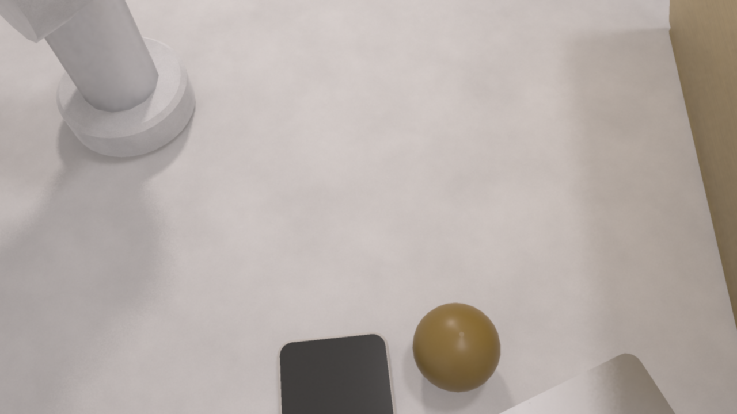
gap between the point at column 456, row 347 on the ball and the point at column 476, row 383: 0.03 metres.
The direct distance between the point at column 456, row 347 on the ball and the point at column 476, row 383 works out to 0.03 metres.
